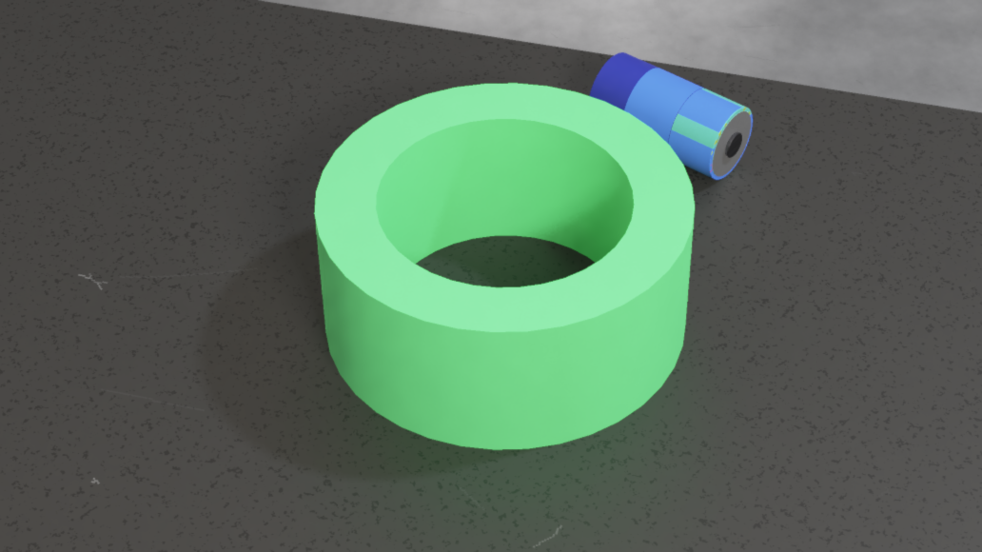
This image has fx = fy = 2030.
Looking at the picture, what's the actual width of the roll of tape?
approx. 10.7 centimeters

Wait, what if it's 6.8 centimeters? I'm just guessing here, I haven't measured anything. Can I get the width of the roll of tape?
approx. 10.7 centimeters

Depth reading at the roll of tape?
approx. 55.9 centimeters

